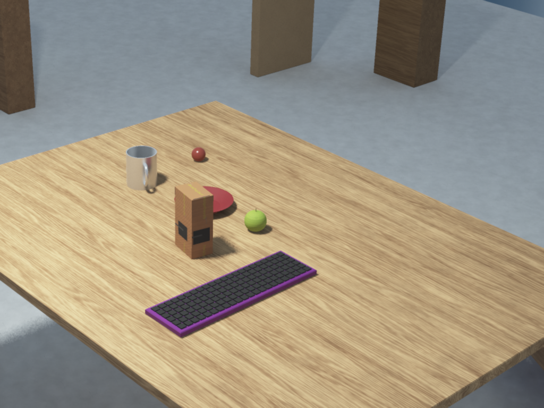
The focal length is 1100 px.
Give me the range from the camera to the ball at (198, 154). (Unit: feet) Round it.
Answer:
Somewhere near 11 ft.
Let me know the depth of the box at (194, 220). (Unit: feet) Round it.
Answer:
Around 9 ft.
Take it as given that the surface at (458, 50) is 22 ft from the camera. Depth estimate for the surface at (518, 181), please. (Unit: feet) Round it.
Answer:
It's 17 ft away.
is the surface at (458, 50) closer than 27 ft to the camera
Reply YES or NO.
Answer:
YES.
